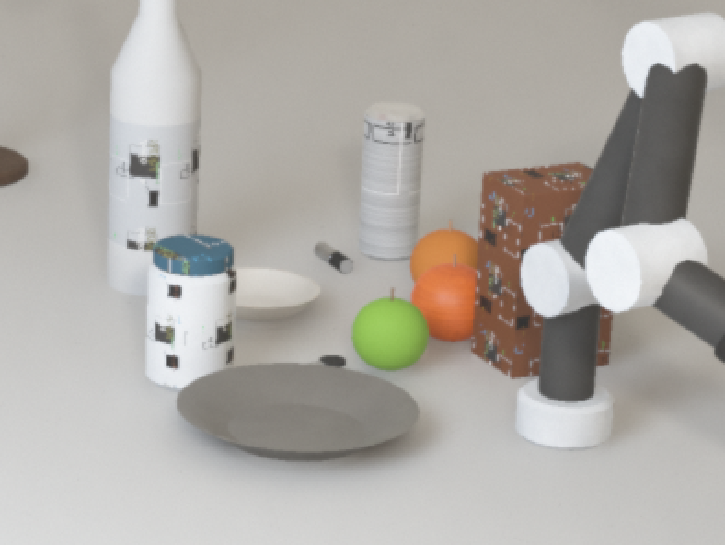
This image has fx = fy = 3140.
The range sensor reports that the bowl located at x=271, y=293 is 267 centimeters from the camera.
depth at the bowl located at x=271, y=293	267 centimeters
